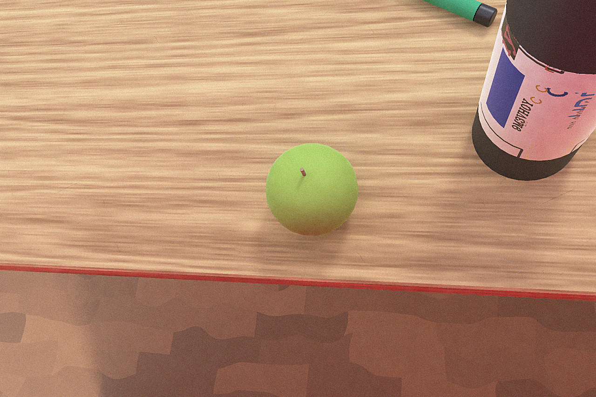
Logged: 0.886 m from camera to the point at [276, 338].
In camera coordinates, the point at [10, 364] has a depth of 0.958 m.
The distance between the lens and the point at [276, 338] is 0.886 m.
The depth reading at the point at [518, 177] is 0.301 m.
